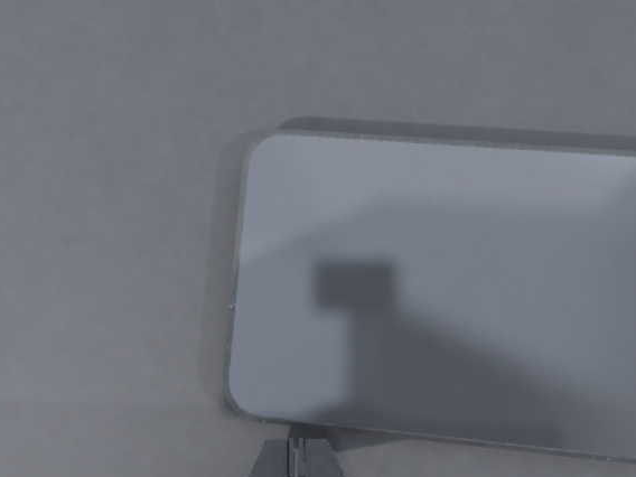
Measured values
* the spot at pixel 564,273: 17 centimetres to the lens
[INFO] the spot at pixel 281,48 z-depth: 19.1 centimetres
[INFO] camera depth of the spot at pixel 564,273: 17 centimetres
